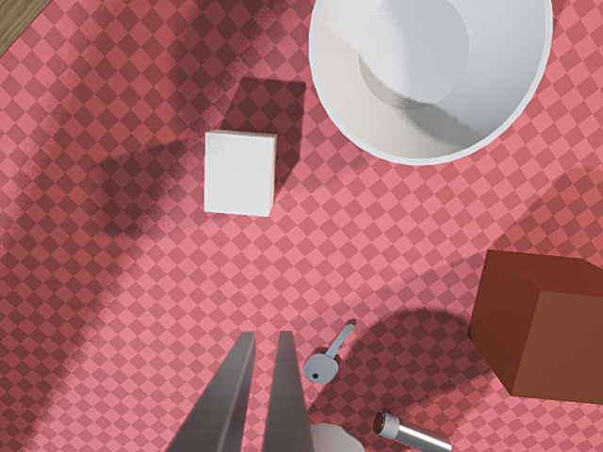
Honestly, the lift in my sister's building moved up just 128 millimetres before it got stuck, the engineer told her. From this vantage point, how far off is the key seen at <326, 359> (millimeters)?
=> 254 millimetres.
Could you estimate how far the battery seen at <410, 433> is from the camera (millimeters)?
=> 258 millimetres.
